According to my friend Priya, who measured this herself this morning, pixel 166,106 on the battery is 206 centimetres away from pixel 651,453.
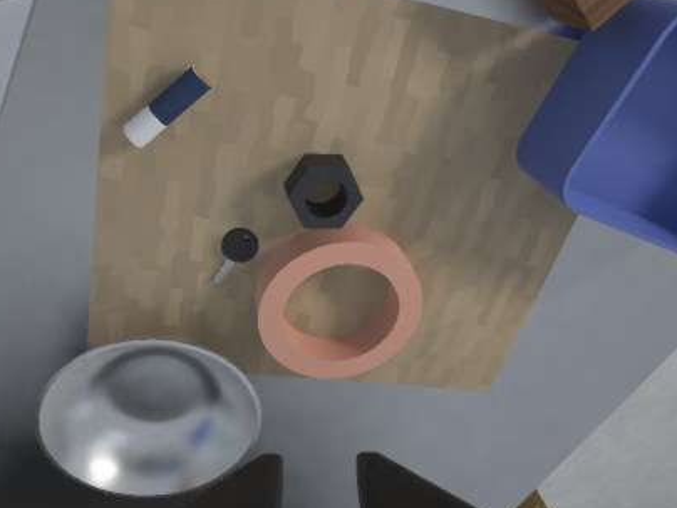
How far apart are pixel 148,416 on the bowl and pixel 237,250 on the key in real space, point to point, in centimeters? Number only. 14.8
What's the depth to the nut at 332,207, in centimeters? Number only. 32.9
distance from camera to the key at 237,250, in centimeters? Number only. 33.8
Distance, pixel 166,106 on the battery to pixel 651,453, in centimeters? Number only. 206
